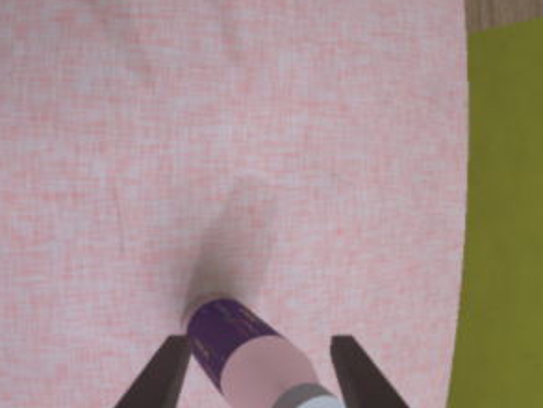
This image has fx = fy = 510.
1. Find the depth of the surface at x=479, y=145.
Its depth is about 74 centimetres.
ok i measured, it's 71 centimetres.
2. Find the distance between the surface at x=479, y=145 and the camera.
That's 71 centimetres.
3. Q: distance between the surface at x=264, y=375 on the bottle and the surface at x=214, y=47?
18 centimetres
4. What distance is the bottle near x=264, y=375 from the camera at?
The depth is 20 centimetres.
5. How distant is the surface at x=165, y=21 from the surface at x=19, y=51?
It comes to 8 centimetres.
